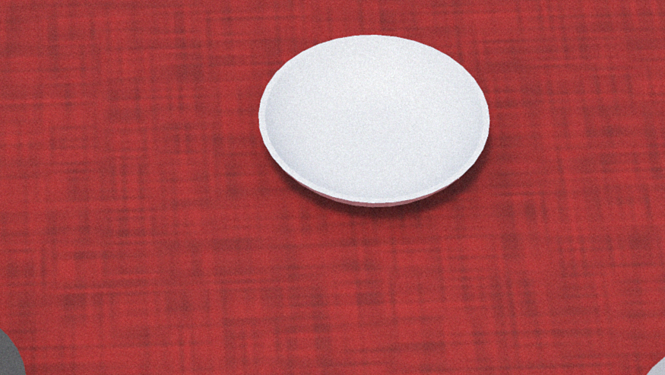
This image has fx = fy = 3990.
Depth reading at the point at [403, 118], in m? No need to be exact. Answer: Somewhere near 2 metres.
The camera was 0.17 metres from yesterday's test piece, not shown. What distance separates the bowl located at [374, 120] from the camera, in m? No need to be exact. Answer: 2 metres.
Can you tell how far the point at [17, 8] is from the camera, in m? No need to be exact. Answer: 2 metres or so.
